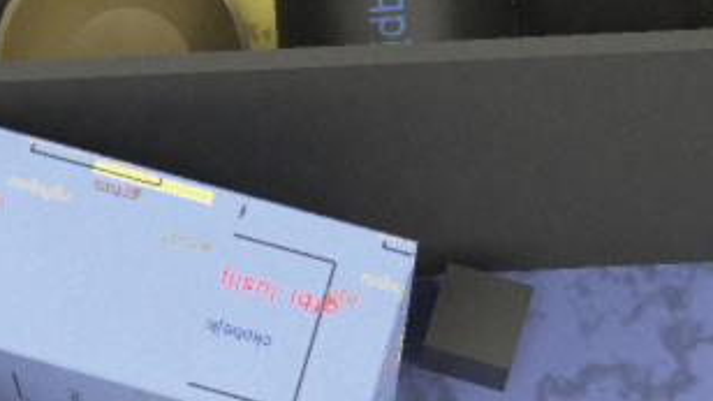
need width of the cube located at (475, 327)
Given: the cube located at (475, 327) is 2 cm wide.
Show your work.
Physical size = 2.0 cm (your figure)
Answer: 2.0 cm
